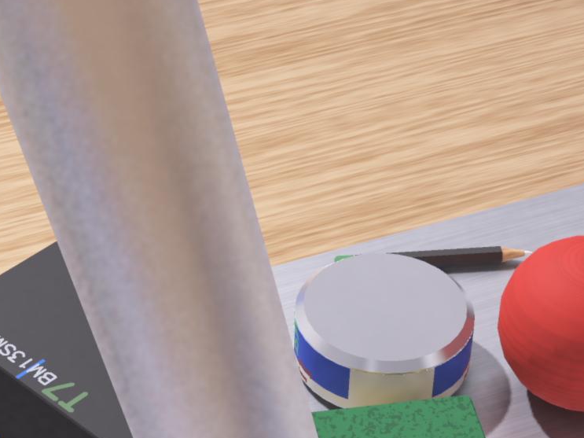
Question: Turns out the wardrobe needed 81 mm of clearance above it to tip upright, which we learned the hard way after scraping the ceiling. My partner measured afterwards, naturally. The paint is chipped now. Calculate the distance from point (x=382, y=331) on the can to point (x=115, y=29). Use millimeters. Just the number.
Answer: 514

